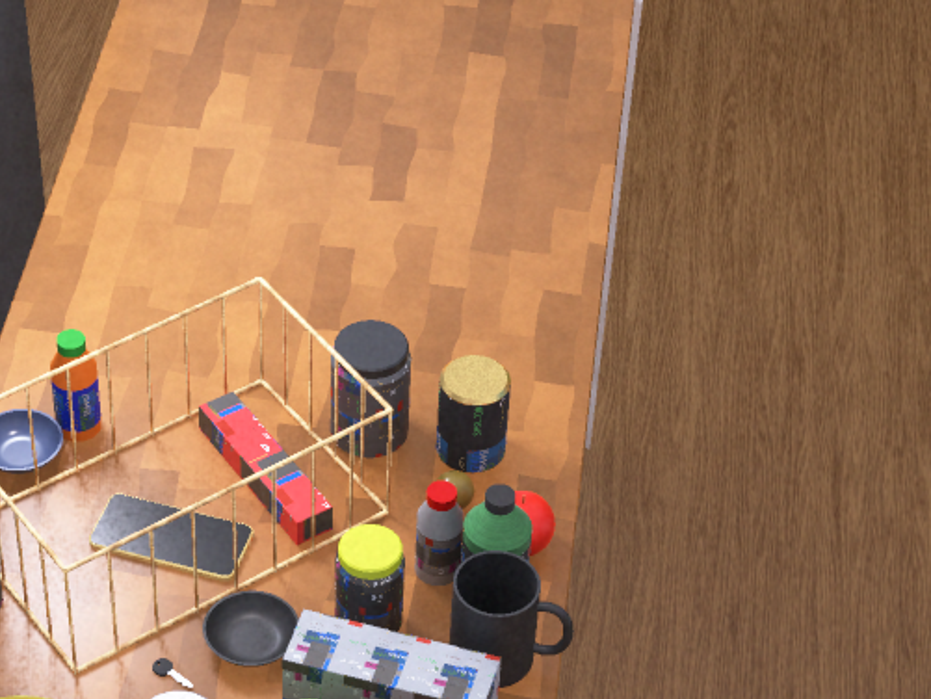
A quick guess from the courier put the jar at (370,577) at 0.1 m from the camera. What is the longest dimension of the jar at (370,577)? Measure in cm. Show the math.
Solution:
Depth ~ 243.0 cm
Opposite edges: (367, 624), (372, 525)
Apparent size = sqrt((372 - 367)**2 + (624 - 525)**2) = 99 px
Focal length ~ 2490 px
Physical size = depth * apparent size / focal length = 243.0 * 99 / 2490 = 9.7 cm
